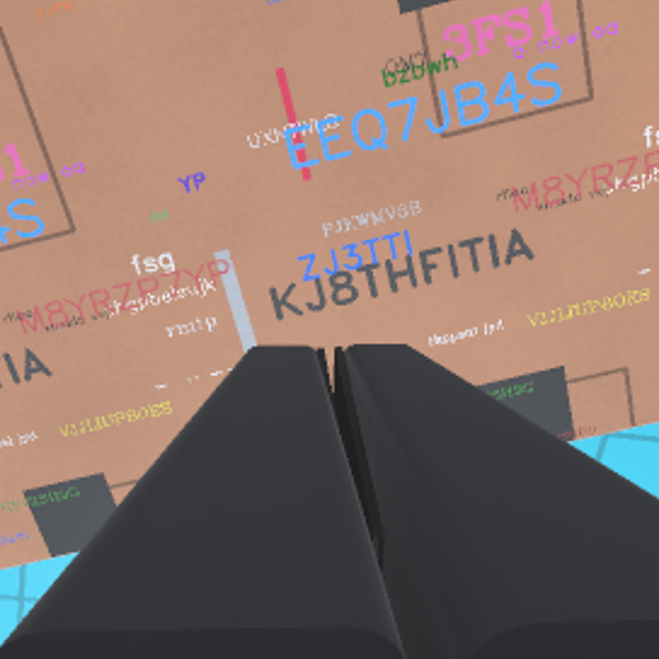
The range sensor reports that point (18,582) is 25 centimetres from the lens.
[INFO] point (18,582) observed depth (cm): 25
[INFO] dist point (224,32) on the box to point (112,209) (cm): 3
